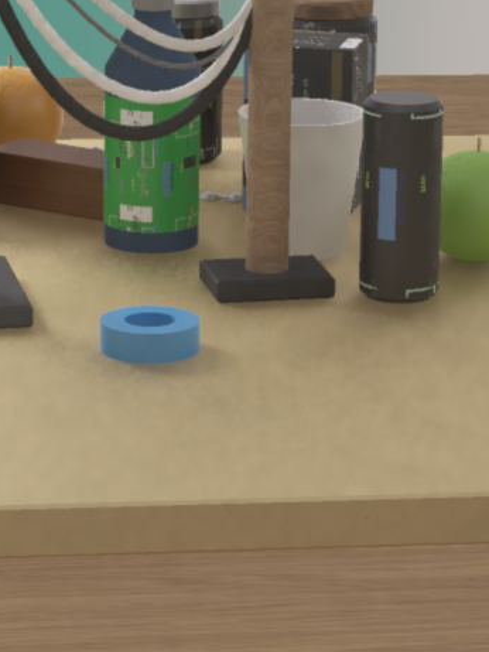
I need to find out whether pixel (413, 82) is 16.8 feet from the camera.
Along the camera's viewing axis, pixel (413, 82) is 22 feet out.
